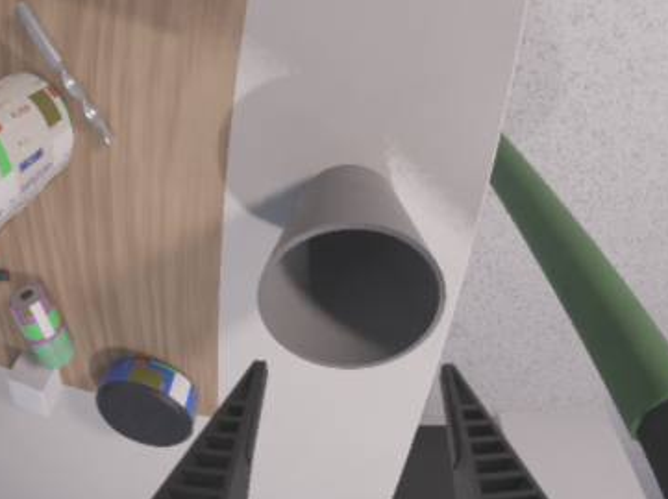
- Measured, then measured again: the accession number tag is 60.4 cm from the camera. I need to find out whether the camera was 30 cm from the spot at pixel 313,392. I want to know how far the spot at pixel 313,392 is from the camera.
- 37.9 cm
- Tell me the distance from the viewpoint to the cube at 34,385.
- 34.4 cm
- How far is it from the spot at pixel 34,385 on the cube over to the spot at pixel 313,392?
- 23.9 cm
